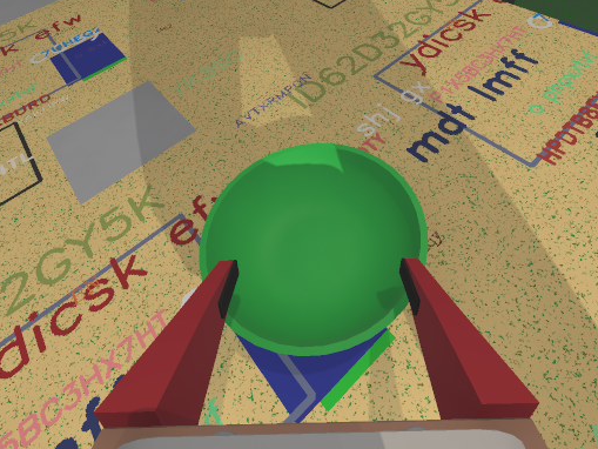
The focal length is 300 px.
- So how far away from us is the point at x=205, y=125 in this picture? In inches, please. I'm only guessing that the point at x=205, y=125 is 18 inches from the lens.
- 9 inches
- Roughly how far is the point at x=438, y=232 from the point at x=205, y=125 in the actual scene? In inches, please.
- 7 inches
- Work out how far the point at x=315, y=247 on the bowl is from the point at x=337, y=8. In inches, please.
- 9 inches
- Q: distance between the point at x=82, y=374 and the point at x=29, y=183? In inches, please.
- 6 inches
